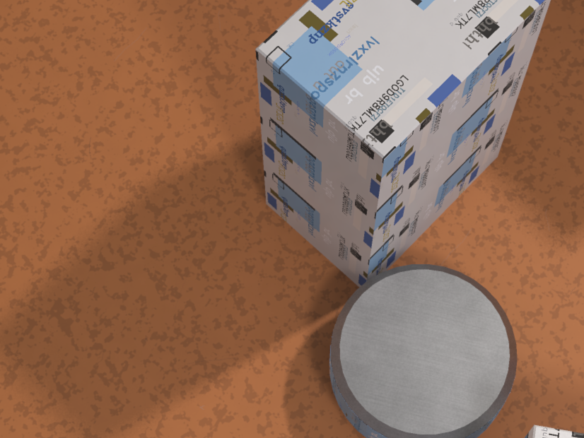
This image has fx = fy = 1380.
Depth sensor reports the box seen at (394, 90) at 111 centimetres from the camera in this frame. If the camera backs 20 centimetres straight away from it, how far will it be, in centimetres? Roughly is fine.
That would be 131 centimetres.

